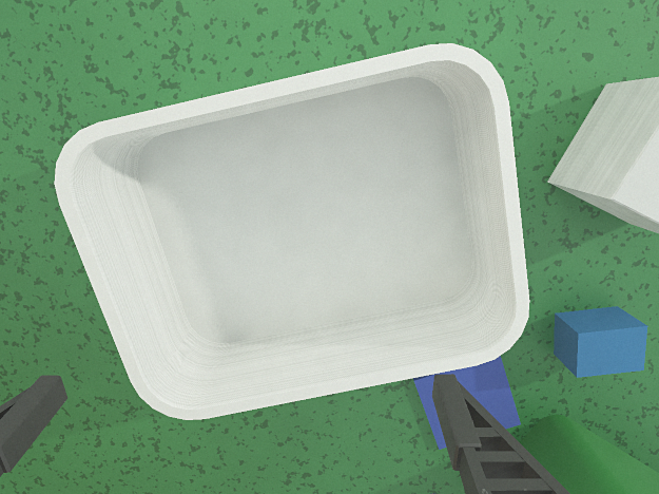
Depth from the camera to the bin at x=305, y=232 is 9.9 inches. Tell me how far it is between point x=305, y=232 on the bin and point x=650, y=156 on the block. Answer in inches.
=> about 6.8 inches
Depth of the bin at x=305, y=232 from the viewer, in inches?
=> 9.9 inches
